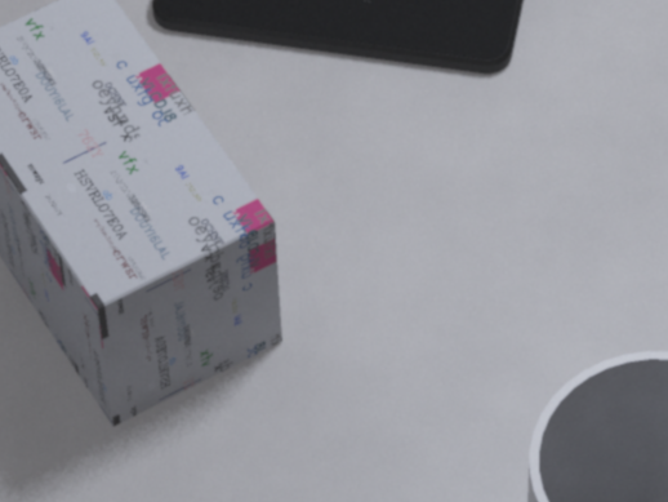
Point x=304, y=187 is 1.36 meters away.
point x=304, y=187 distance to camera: 1.36 meters
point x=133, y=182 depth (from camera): 1.27 meters
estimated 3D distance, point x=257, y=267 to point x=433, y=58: 0.15 meters
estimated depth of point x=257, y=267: 1.27 meters
